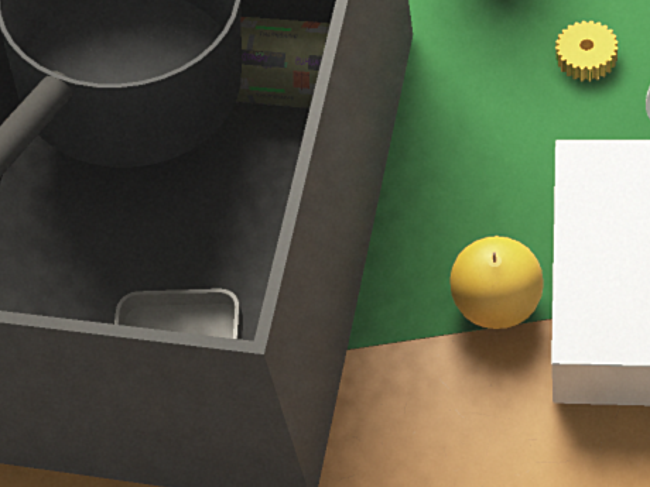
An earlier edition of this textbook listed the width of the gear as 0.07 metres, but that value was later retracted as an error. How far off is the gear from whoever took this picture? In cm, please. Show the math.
True size ≈ 4.4 cm
Edges: (557, 51), (616, 51)
Apparent size = 616 − 557 = 59 px
Focal length ≈ 1750 px
Distance from the camera = focal length × true size ÷ apparent size = 1750 × 4.4 ÷ 59 = 130.5 cm
